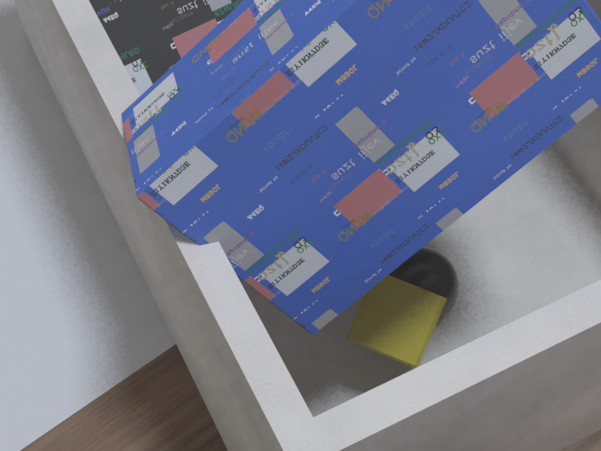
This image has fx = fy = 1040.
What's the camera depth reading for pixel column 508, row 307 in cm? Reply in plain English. 55.6 cm from the camera.
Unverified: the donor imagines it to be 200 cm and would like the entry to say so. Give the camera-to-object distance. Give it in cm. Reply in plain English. That's 55.6 cm.
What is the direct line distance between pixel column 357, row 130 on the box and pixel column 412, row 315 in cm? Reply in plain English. 14.2 cm
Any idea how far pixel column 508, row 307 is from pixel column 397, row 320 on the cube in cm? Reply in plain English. Approximately 9.6 cm.
